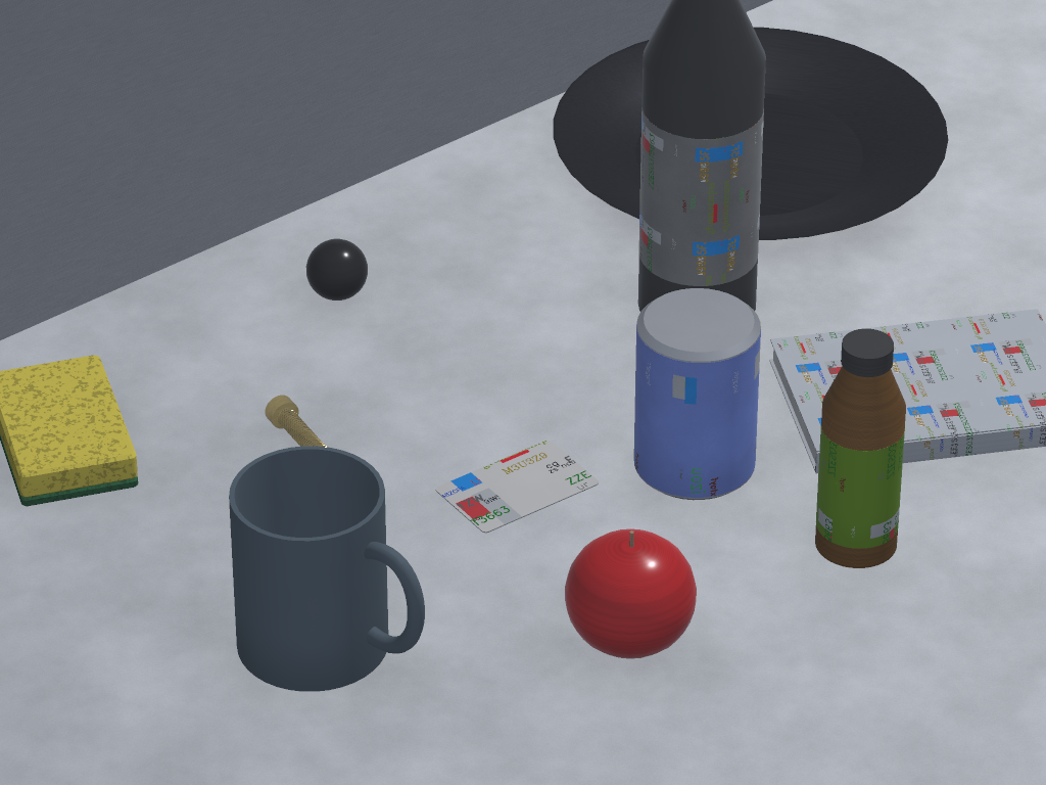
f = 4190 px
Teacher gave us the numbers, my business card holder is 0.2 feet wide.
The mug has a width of 0.3 feet.
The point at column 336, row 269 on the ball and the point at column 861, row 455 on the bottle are 1.4 feet apart.
